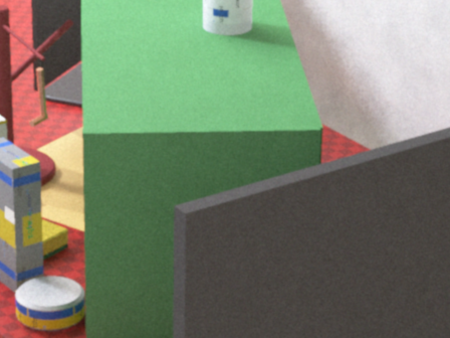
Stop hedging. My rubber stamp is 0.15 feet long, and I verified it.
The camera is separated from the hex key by 8 feet.
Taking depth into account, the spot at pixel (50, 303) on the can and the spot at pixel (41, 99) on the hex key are 1 foot apart.
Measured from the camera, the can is 7 feet away.
